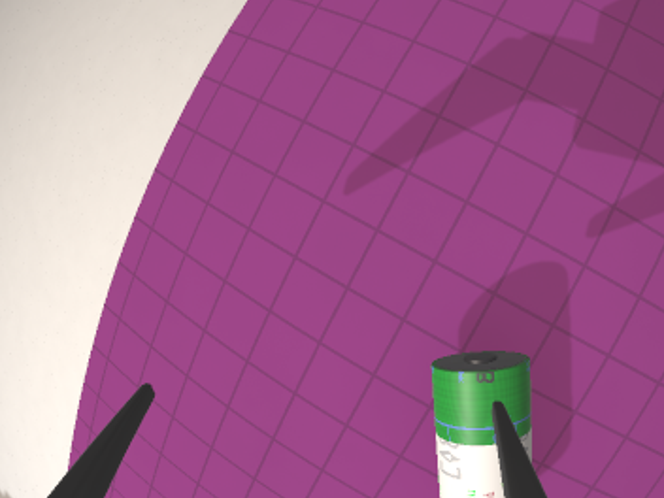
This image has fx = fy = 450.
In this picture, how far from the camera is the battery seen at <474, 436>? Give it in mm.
124
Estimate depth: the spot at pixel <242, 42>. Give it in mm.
195
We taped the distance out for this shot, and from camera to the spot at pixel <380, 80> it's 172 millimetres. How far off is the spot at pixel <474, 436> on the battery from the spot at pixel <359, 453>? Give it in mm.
62
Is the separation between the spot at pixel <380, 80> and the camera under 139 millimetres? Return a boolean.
False
